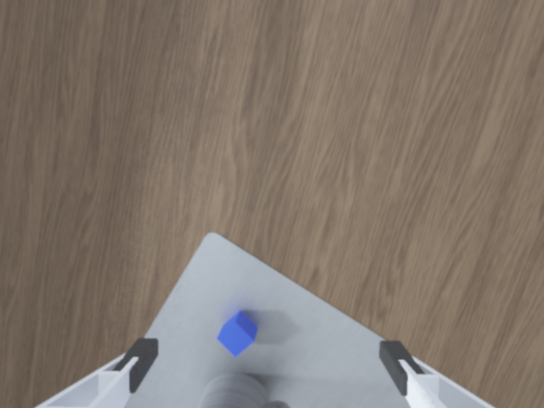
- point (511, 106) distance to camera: 40.7 cm
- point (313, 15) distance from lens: 41.1 cm
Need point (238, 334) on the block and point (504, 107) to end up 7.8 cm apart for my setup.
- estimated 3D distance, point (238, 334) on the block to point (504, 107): 35.7 cm
